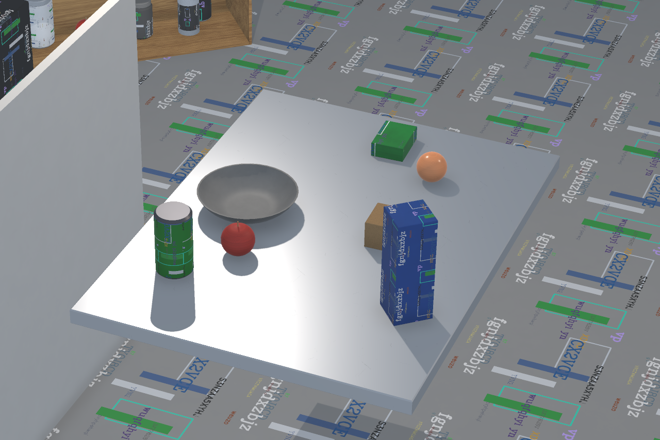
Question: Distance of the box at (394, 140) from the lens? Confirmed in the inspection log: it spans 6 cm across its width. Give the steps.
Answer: Physical size ~ 6.0 cm (your figure)
Edge pixels: (375, 137), (412, 144)
Apparent size = sqrt((412 - 375)**2 + (144 - 137)**2) = 38 px
Focal length ~ 2050 px
Distance from the camera = focal length * physical size / apparent size = 2050 * 6.0 / 38 = 323.7 cm
